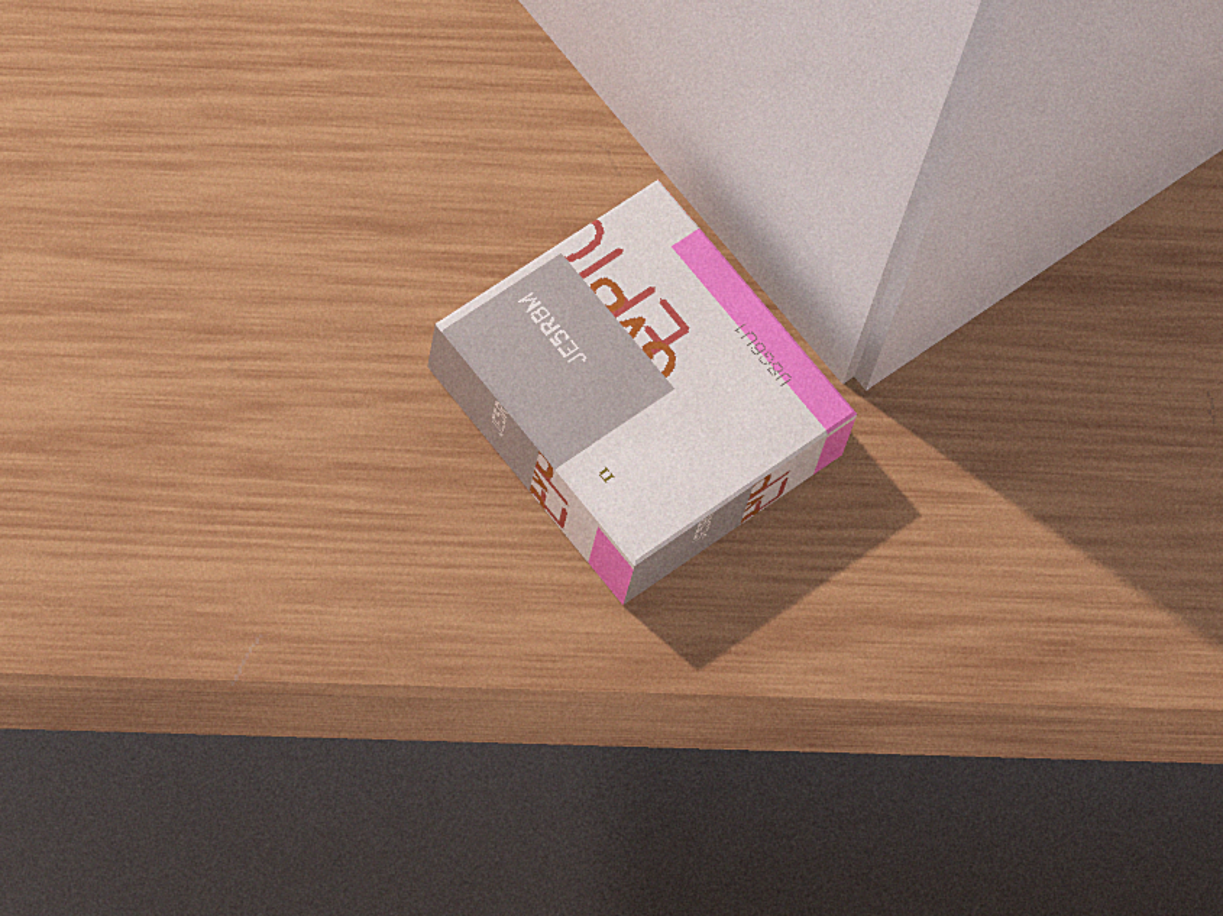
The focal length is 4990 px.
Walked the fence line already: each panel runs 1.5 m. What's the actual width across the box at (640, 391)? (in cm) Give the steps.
Depth ≈ 113.3 cm
Edges: (524, 483), (755, 294)
Span in the image = sqrt((755 - 524)^2 + (483 - 294)^2) = 298 px
True span = depth * span in the image / focal length = 113.3 * 298 / 4990 = 6.8 cm
